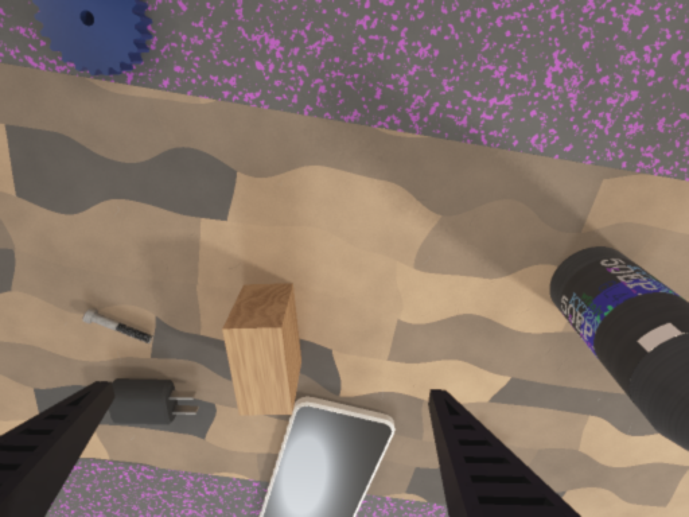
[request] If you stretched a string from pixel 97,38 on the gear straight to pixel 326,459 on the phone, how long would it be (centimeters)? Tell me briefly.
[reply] My estimate is 28.3 cm.
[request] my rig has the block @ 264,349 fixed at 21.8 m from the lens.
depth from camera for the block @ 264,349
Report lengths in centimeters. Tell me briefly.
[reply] Roughly 21.8 cm. The 21.8 m figure must have the wrong number or unit.
